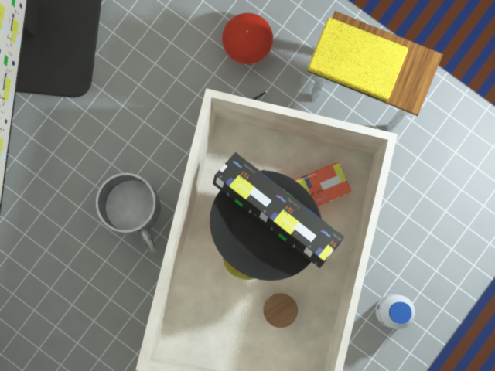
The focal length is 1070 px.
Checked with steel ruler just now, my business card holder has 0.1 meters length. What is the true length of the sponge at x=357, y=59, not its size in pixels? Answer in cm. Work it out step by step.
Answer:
Depth ≈ 134.7 cm
Opposite edges: (317, 44), (397, 75)
Apparent span = √((397 − 317)² + (75 − 44)²) = 86 px
Actual span = depth × apparent span / focal length = 134.7 × 86 / 1070 = 10.8 cm
